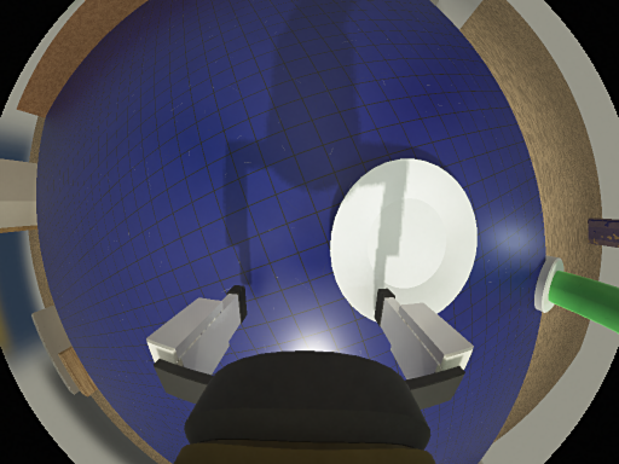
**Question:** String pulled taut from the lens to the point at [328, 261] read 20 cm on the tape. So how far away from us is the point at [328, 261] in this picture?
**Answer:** 20 cm

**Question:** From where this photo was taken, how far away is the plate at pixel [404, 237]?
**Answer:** 19 cm

